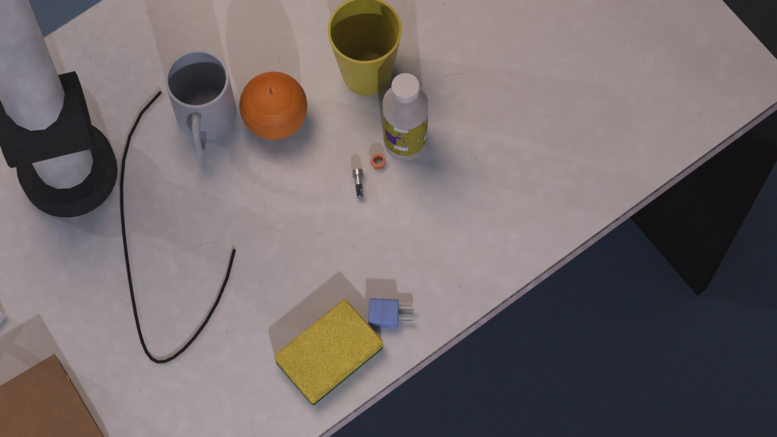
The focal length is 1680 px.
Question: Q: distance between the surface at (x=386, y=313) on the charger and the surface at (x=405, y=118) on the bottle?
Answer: ~0.22 m.

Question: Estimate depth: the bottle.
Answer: ~1.85 m.

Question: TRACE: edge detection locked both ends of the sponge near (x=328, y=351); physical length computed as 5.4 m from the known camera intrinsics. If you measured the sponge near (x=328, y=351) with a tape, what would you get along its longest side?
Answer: It looks closer to 0.11 m, so I'd double-check that 5.4 m.

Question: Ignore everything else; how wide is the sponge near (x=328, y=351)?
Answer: ~0.07 m.

